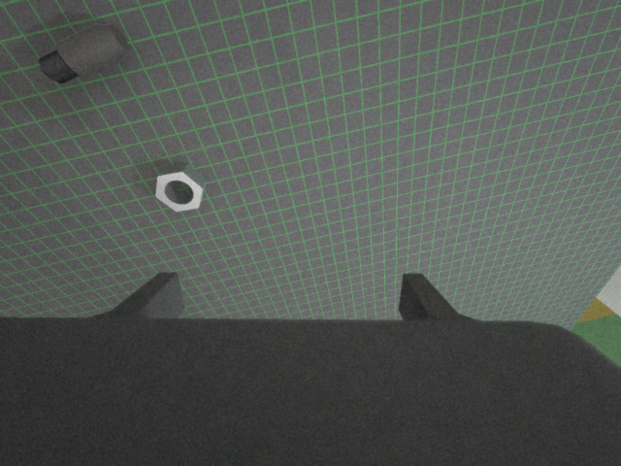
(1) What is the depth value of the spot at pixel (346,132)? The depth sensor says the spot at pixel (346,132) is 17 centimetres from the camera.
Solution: 17 centimetres
